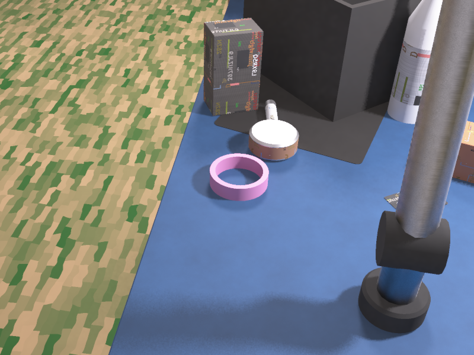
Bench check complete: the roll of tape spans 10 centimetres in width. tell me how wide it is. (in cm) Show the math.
Physical span = 10.0 cm (from the question)
So the width is 10.0 cm.
